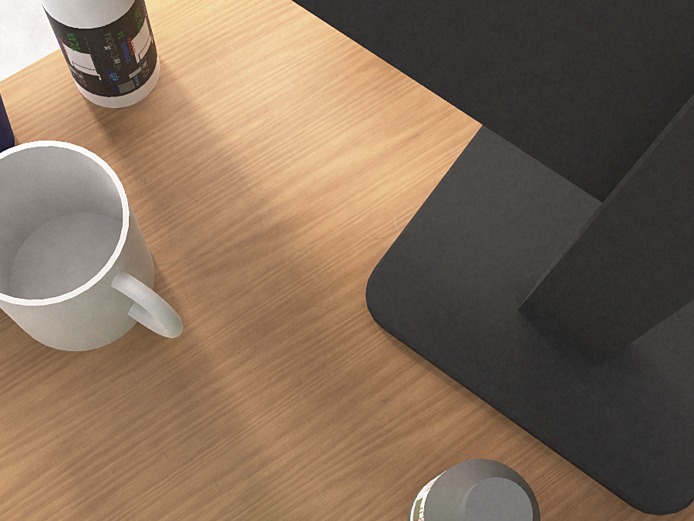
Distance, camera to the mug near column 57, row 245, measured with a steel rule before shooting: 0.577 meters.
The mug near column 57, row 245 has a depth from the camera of 0.577 meters.
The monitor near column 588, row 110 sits 0.416 meters from the camera.
